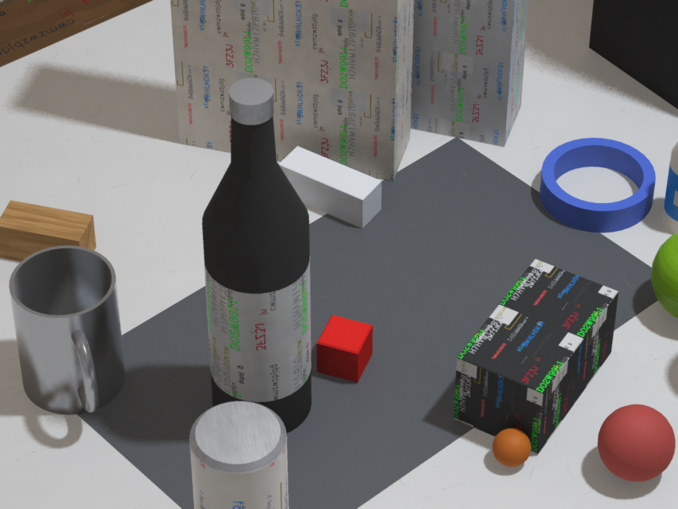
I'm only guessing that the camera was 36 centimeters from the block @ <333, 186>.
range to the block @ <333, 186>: 176 centimeters
